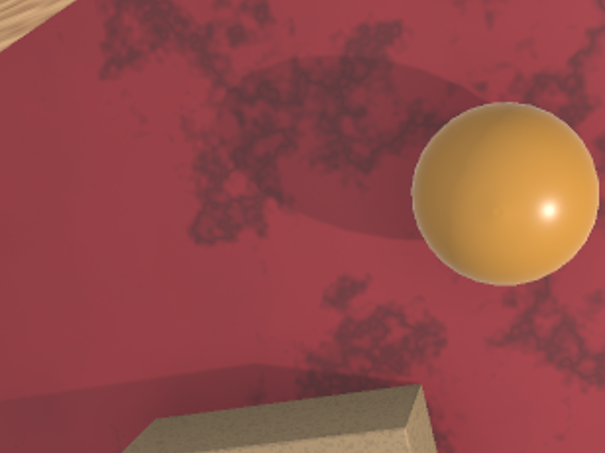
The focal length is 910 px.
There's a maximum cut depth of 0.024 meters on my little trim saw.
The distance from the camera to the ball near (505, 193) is 0.301 meters.
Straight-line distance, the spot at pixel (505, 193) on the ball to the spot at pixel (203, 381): 0.184 meters.
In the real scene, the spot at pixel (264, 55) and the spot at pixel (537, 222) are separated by 0.141 meters, point to point.
